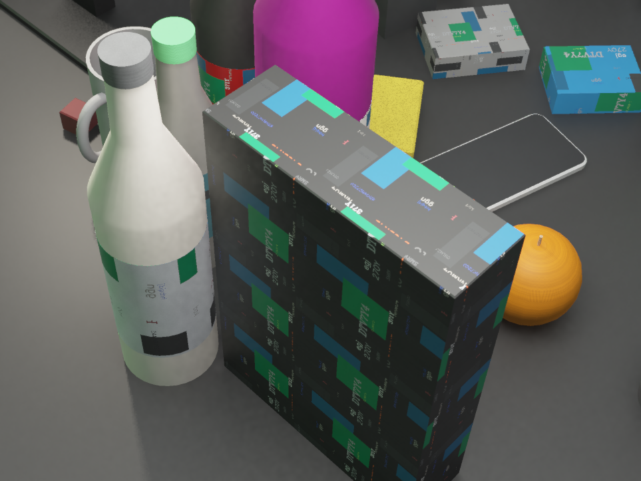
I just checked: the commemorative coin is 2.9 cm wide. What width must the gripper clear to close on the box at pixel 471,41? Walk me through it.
Depth ≈ 102.9 cm
Opposite edges: (420, 46), (523, 35)
Size in pixels = √((523 - 420)² + (46 - 35)²) = 104 px
Focal length ≈ 1020 px
Physical size = depth · size in pixels / focal length = 102.9 · 104 / 1020 = 10.5 cm
